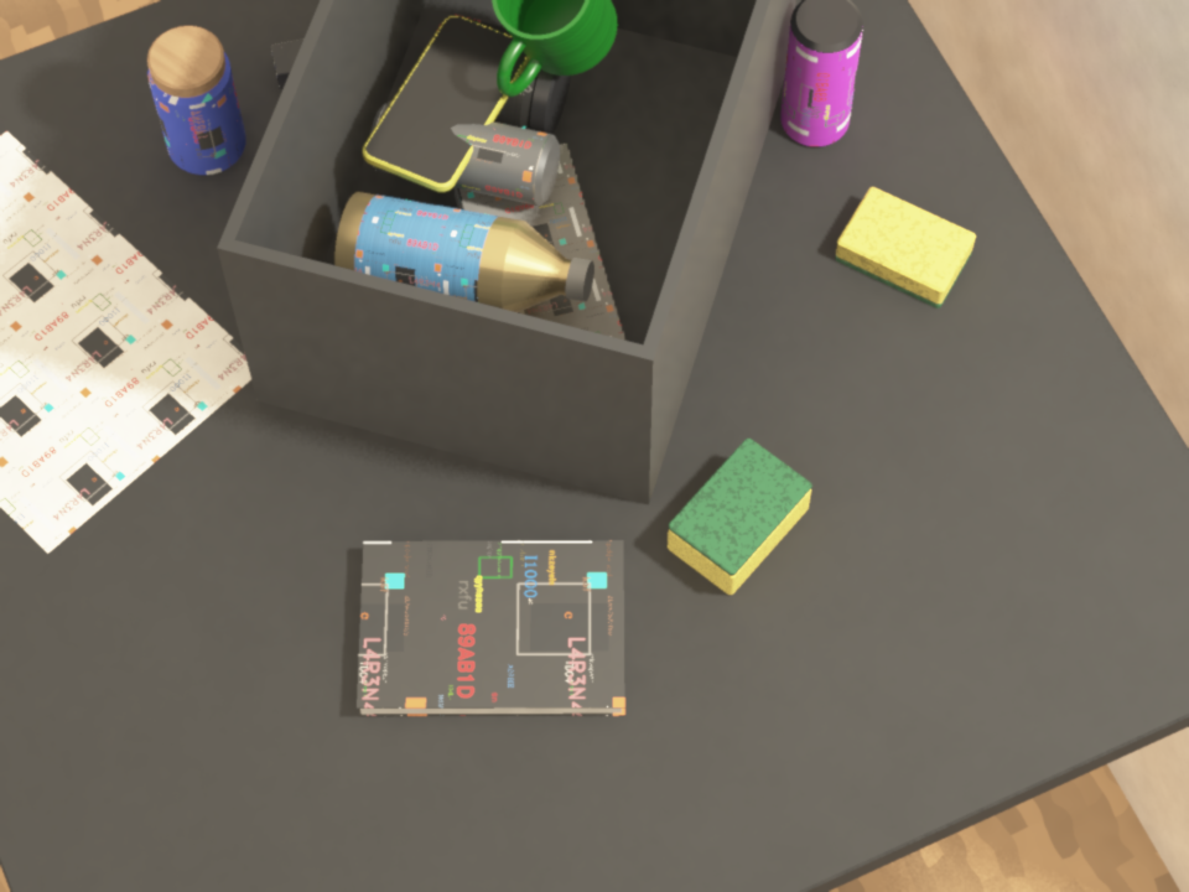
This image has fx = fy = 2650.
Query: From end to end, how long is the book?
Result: 0.18 m end to end.
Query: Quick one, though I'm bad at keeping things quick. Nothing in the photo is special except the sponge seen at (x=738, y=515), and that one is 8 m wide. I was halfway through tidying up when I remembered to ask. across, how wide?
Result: About 0.06 m, going by the photo. Is 8 m a typo?
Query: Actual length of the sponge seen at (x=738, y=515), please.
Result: That's around 0.1 m.
